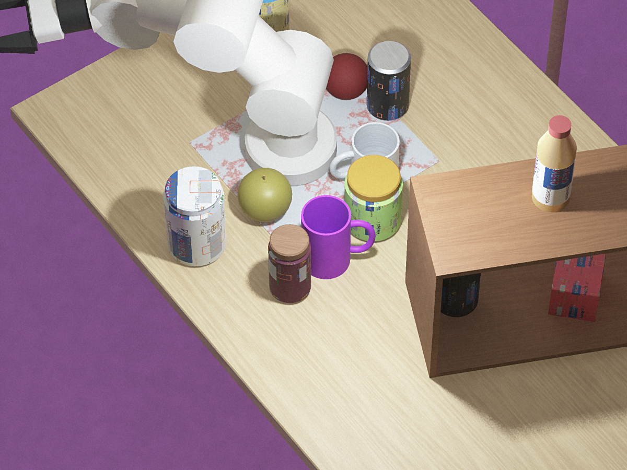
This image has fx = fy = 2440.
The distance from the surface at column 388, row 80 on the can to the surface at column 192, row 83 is 0.33 m.
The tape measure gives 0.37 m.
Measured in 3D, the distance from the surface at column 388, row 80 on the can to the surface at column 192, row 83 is 0.37 m.
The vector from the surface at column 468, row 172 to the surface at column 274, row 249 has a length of 0.34 m.
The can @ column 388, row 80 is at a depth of 4.13 m.
